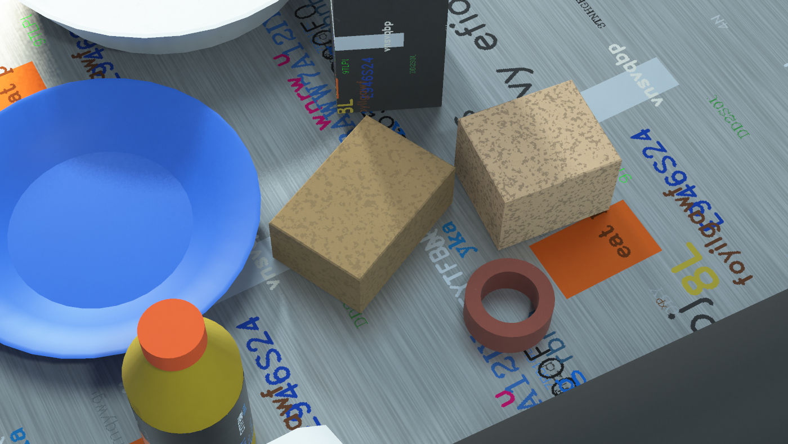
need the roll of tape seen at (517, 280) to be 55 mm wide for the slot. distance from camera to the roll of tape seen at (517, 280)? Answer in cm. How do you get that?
Actual size ≈ 4.8 cm
Edge pixels: (464, 300), (553, 311)
Size in the image = √((553 − 464)² + (311 − 300)²) = 90 px
Focal length ≈ 1370 px
Depth = focal length × actual size / size in the image = 1370 × 4.8 / 90 = 73.1 cm
